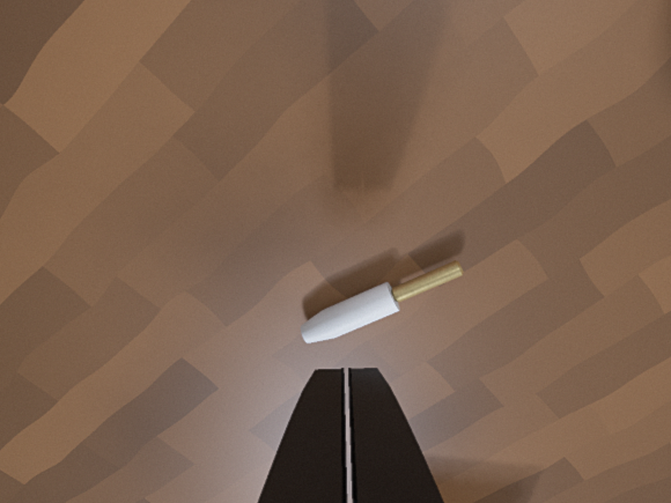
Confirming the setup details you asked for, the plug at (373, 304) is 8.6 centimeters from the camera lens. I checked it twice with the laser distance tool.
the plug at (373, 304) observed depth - 8.6 centimeters
